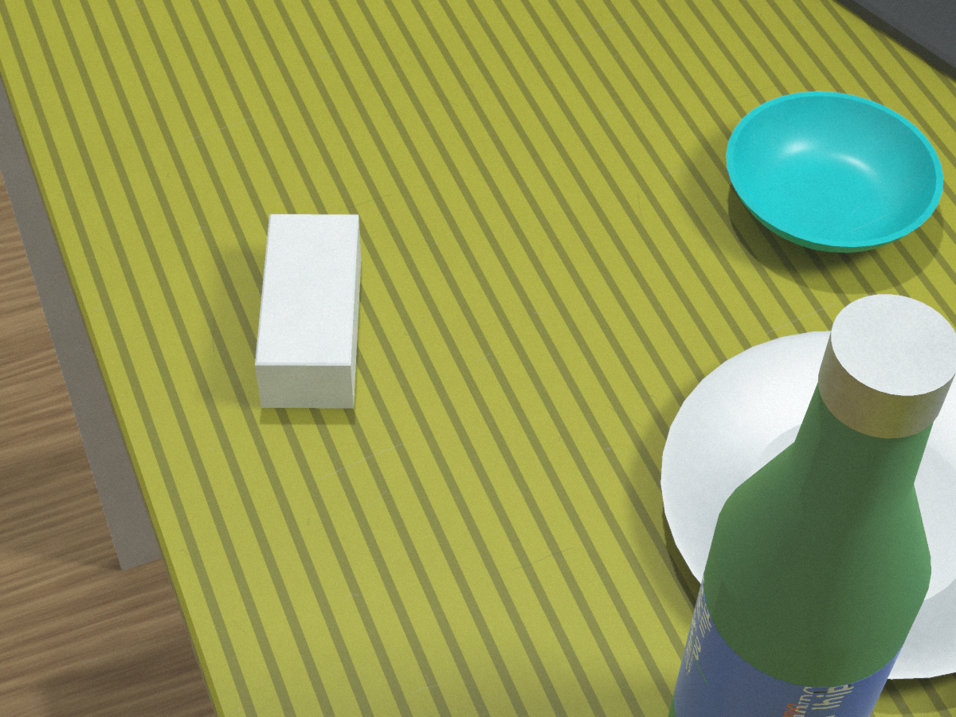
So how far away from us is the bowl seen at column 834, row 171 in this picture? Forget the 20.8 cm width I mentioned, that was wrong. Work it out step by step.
True size ≈ 9.2 cm
Opposite edges: (726, 154), (942, 190)
Size in pixels = sqrt((942 - 726)^2 + (190 - 154)^2) = 219 px
Focal length ≈ 1640 px
Depth = focal length * true size / size in pixels = 1640 * 9.2 / 219 = 68.9 cm
